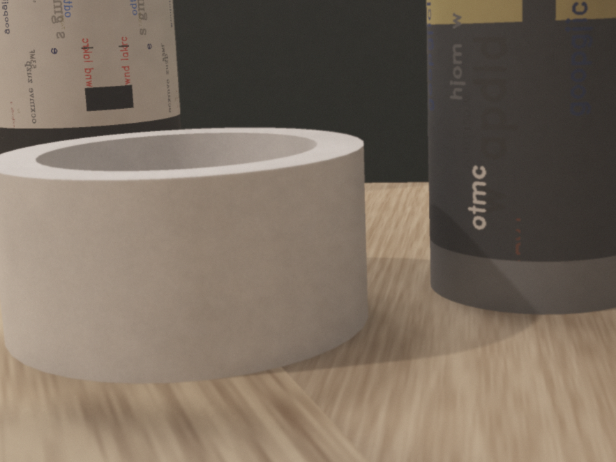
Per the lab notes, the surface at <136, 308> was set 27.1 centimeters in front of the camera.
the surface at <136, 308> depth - 27.1 centimeters
